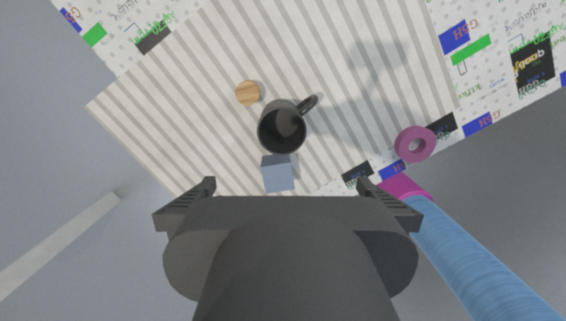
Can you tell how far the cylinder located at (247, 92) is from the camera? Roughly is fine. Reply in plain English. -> 36 cm, roughly.
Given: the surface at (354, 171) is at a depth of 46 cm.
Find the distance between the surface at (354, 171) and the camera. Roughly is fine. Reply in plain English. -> 46 cm, going by the figure you gave.
